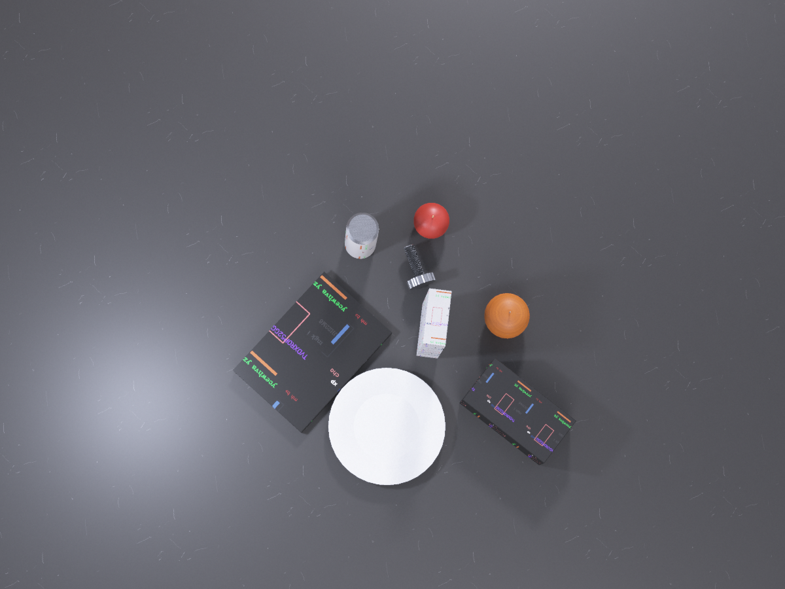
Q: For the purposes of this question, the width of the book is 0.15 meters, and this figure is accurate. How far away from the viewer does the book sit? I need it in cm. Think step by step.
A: True span = 15.0 cm (your figure)
Endpoints: (278, 320), (346, 382)
Apparent span = √((346 − 278)² + (382 − 320)²) = 92 px
Focal length ≈ 1560 px
Depth = focal length × true span / apparent span = 1560 × 15.0 / 92 = 254.3 cm
